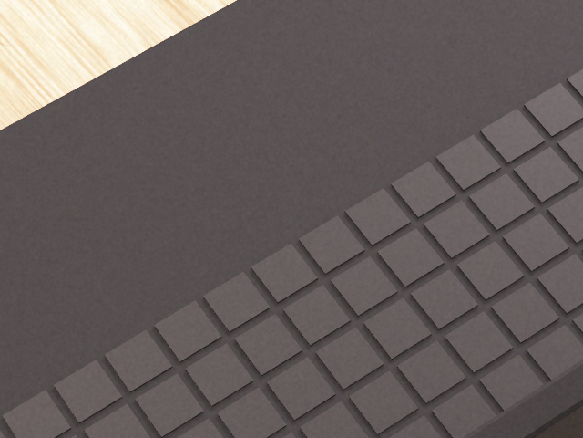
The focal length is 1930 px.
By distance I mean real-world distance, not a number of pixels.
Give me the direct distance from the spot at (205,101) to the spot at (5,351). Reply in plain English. That's roughly 11.5 centimeters.
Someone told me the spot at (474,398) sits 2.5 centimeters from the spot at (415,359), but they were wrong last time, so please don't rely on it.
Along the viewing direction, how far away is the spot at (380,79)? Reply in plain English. About 68.1 centimeters from the camera.
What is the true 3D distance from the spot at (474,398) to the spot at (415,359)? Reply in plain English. It's about 2.3 centimeters.
